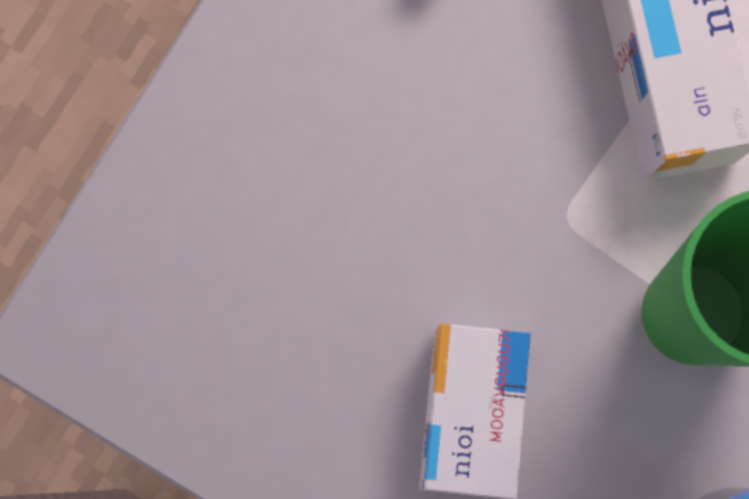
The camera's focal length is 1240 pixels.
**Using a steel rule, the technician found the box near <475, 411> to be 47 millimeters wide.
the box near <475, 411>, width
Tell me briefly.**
Based on your figure, 47 millimeters.

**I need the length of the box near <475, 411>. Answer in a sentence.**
It's 82 millimeters long.

